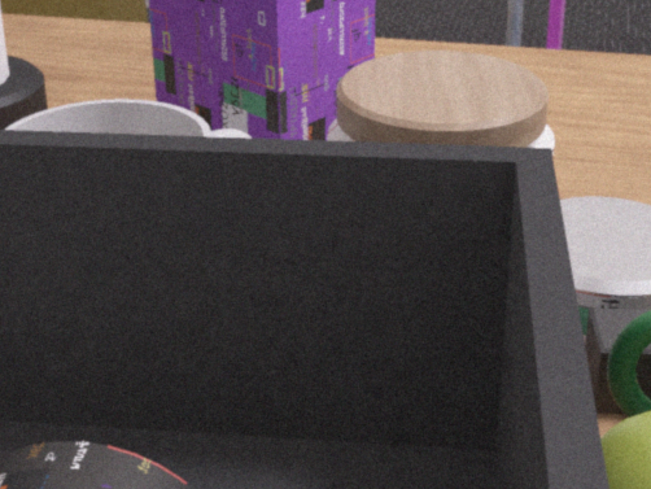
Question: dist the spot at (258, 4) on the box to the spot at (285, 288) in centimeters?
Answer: 14.7

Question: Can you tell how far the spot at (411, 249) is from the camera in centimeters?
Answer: 39.2

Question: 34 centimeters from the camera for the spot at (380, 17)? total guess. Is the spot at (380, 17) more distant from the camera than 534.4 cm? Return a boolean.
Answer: false

